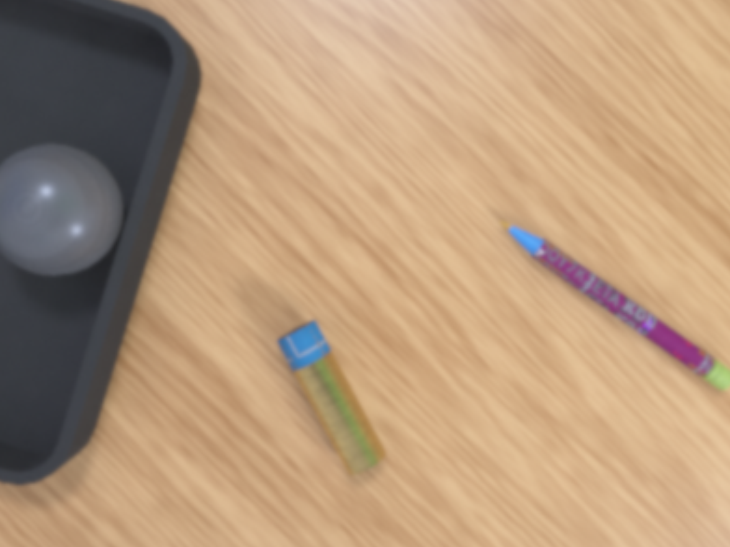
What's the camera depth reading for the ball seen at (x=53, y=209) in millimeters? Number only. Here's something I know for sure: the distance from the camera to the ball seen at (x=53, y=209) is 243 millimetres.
243
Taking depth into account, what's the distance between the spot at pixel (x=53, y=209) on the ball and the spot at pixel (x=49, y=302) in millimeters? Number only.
59
